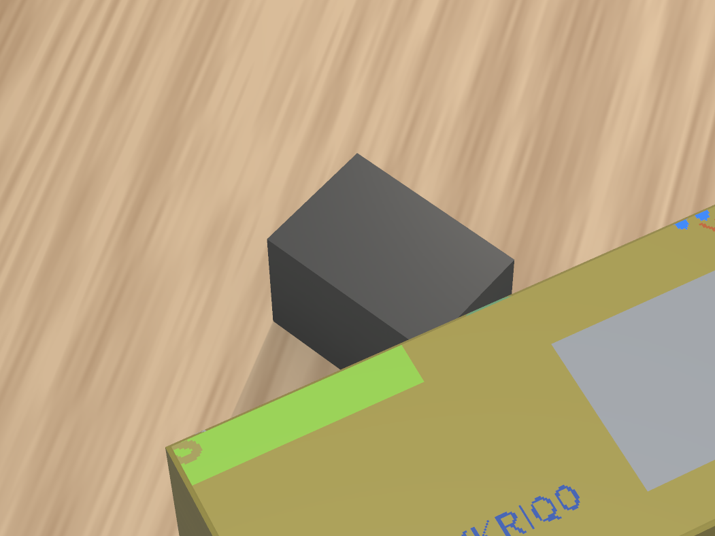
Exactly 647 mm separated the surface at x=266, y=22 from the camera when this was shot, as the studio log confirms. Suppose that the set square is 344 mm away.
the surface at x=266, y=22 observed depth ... 647 mm
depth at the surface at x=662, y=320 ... 331 mm
